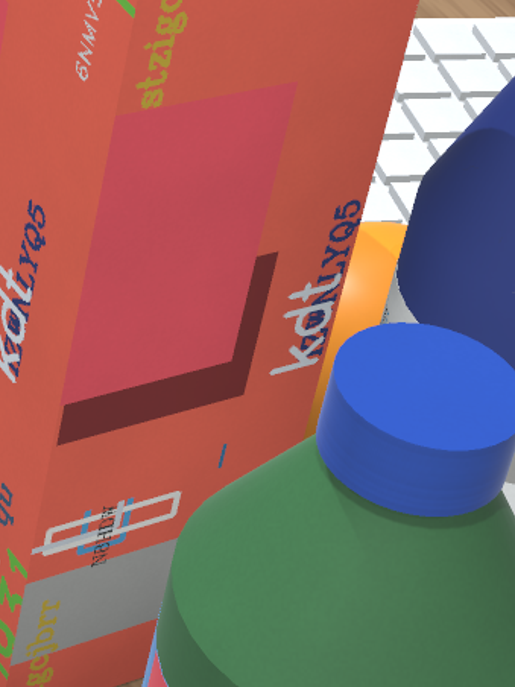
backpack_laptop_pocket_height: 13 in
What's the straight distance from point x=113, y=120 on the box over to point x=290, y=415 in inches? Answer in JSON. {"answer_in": 3.8}
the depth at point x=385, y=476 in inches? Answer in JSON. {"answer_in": 14.7}
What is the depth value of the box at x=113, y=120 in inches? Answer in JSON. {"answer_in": 16.5}
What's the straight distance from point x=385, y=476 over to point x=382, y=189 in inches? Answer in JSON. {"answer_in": 11.3}
